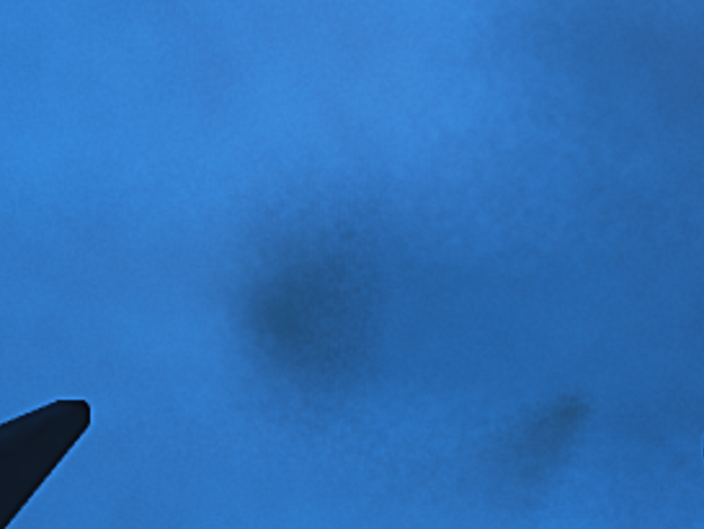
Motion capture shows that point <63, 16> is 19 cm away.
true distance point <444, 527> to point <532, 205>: 8.1 cm
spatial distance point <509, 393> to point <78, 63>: 12.5 cm
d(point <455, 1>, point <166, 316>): 10 cm
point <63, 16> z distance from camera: 19 cm
